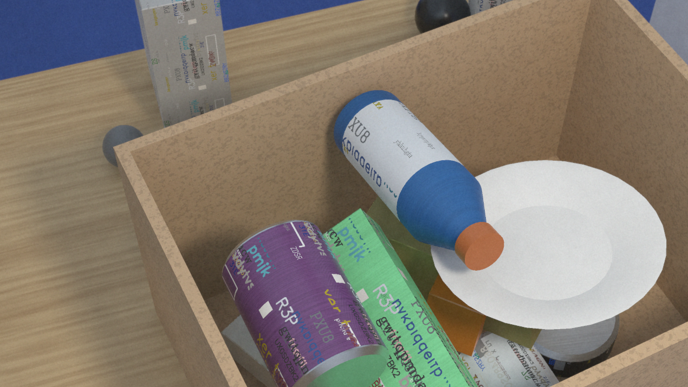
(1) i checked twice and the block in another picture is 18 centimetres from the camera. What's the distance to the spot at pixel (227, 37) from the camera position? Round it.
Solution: 117 centimetres
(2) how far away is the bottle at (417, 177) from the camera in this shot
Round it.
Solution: 78 centimetres
